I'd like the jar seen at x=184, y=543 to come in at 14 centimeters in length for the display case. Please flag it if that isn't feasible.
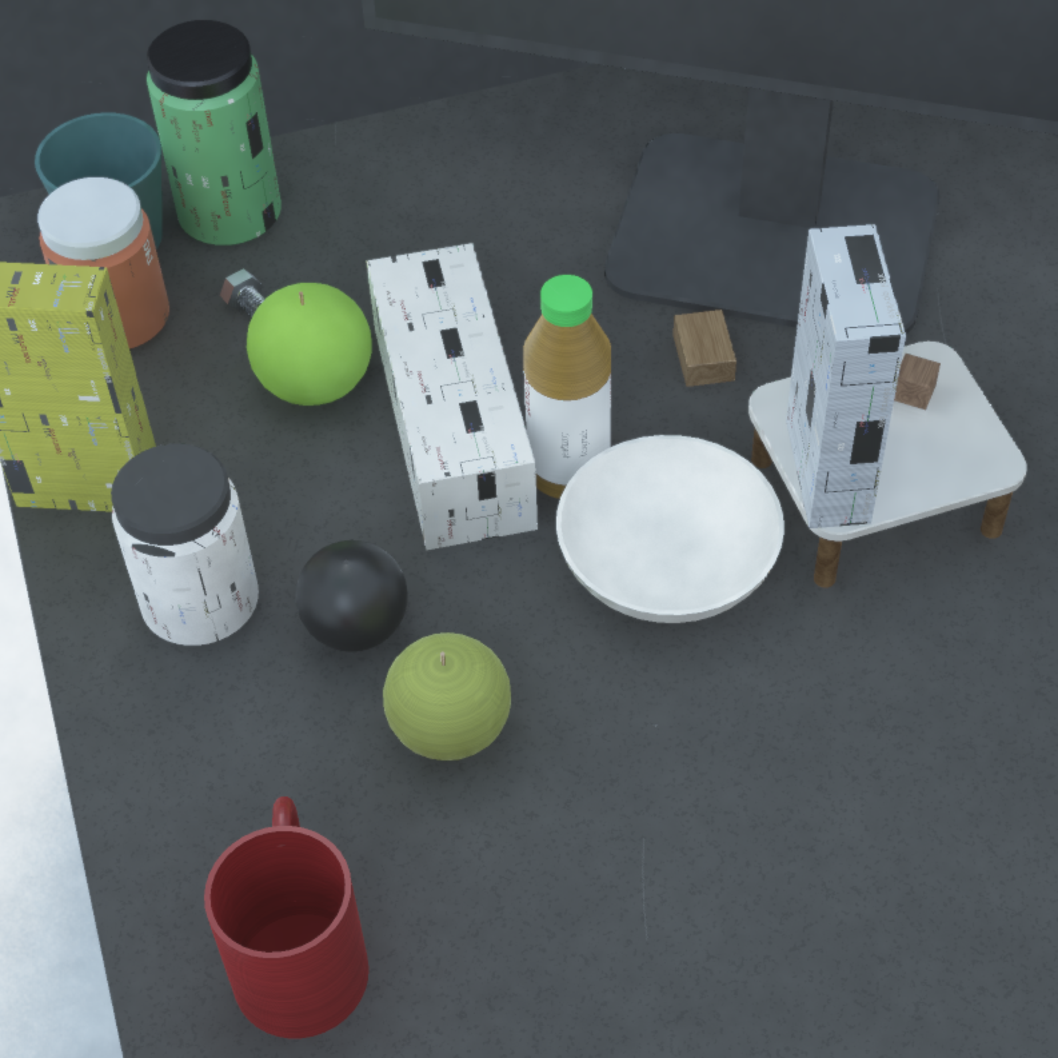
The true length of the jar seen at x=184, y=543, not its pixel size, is 12.6 centimeters.
